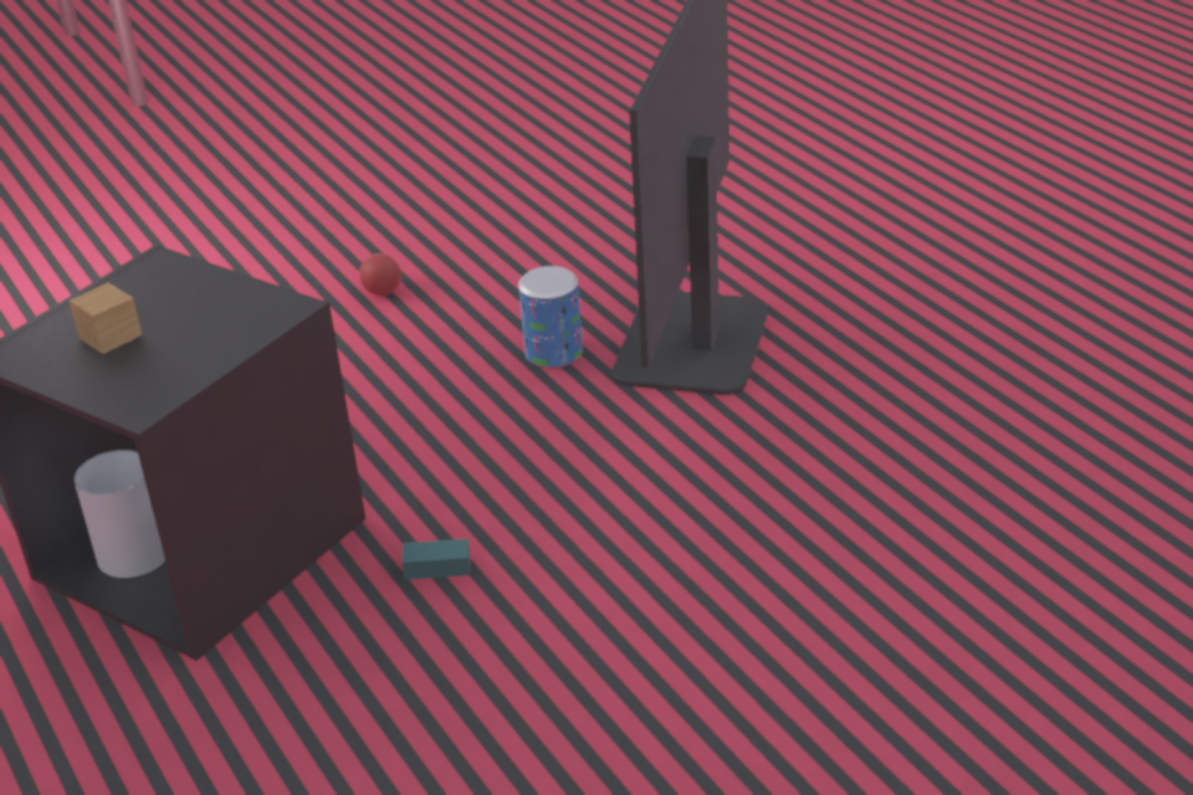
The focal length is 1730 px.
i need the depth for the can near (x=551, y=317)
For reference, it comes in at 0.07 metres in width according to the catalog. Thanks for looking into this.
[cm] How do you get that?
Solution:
Physical size ≈ 7.0 cm (your figure)
Endpoints: (522, 319), (579, 314)
Size in pixels = √((579 - 522)² + (319 - 314)²) = 57 px
Distance from the camera = focal length × physical size / size in pixels = 1730 × 7.0 / 57 = 212.5 cm
